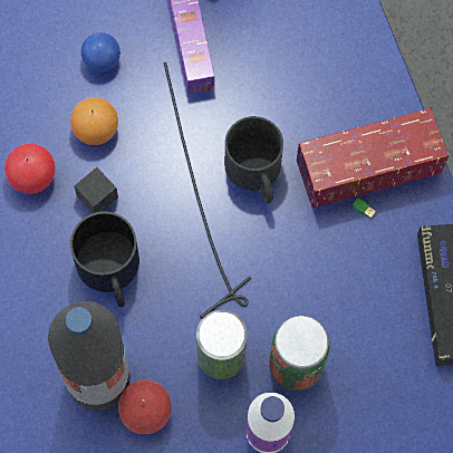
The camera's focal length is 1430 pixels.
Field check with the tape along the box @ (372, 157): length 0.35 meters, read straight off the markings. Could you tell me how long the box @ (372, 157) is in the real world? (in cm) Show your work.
True size ~ 35.0 cm (as stated)
So the length is 35.0 cm.
